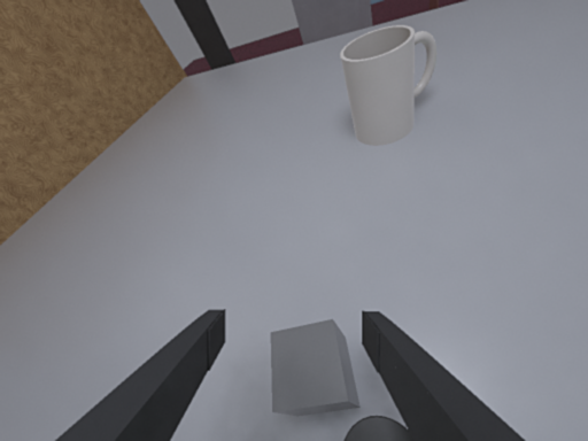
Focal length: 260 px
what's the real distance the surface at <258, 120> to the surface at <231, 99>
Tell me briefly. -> ~15.8 cm
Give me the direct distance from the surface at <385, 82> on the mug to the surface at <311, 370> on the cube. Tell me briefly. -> Just about 25.1 cm.
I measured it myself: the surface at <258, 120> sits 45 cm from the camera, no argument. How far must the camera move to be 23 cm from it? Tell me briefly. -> That comes to 22 cm.
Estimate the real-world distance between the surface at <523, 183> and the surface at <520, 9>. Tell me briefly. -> It comes to 35.9 cm.
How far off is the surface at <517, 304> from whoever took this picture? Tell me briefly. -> The depth is 16.3 cm.
